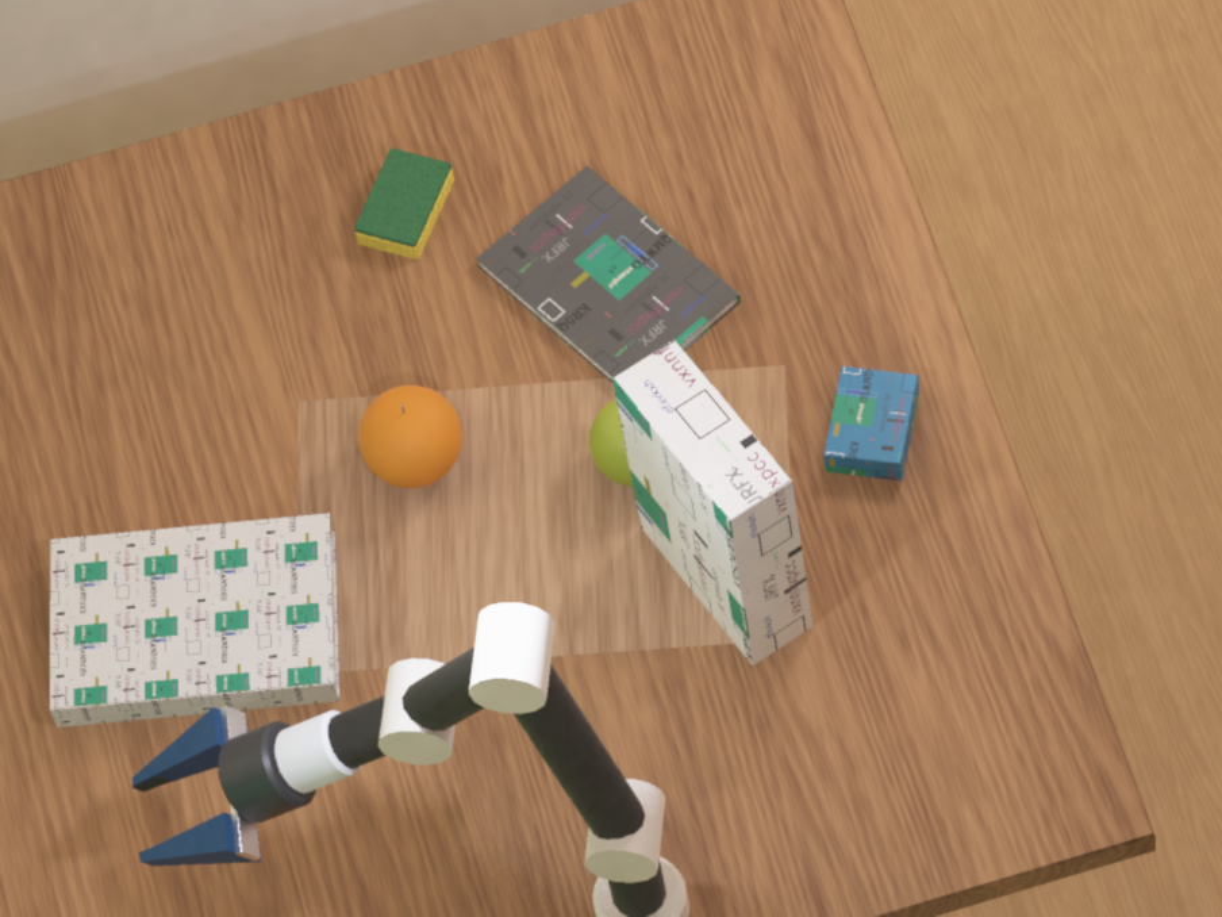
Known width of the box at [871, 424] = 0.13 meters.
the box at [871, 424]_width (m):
0.13
